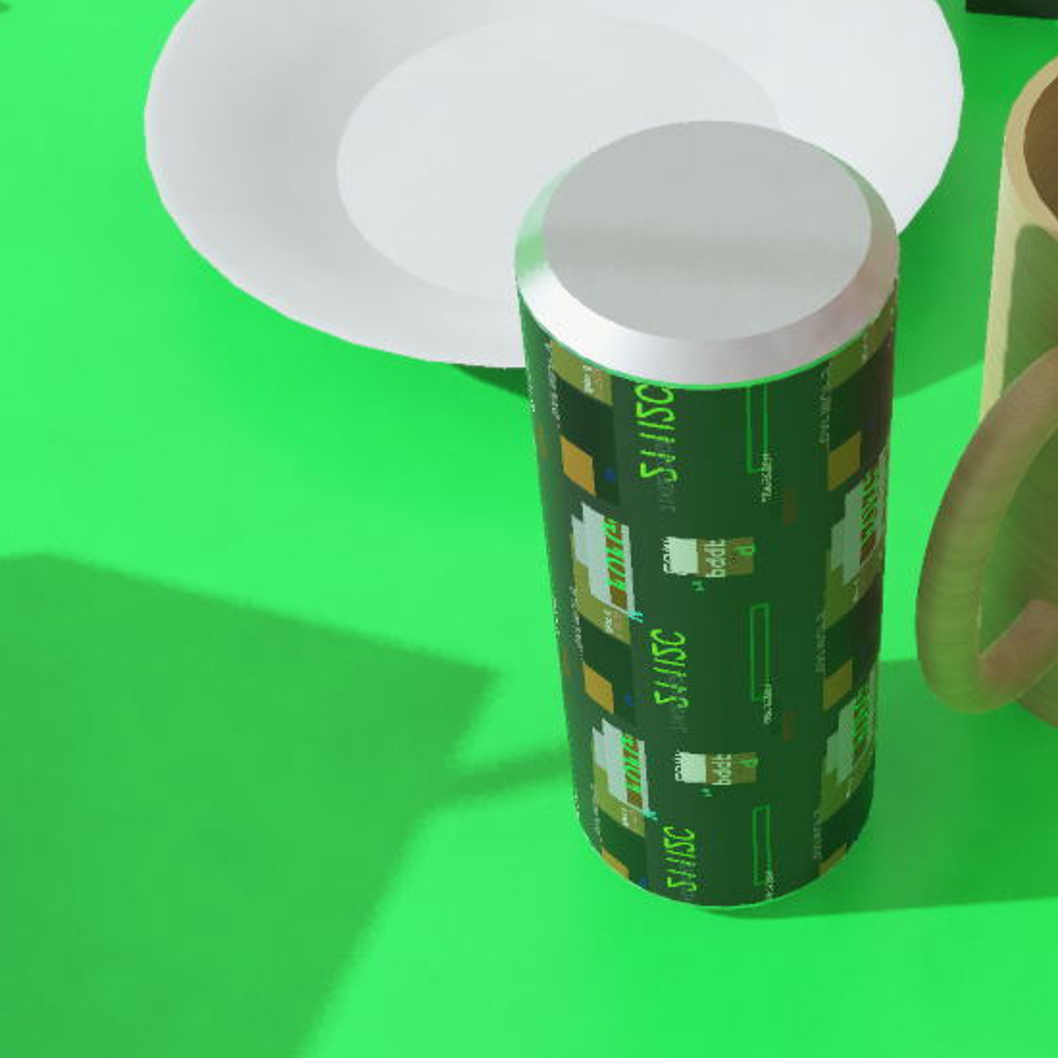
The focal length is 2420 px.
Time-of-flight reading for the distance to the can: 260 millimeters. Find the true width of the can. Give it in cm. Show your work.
Depth ~ 26.0 cm (given)
Opposite edges: (543, 515), (885, 515)
Span in pixels = 885 - 543 = 342 px
Actual span = depth * span in pixels / focal length = 26.0 * 342 / 2420 = 3.7 cm
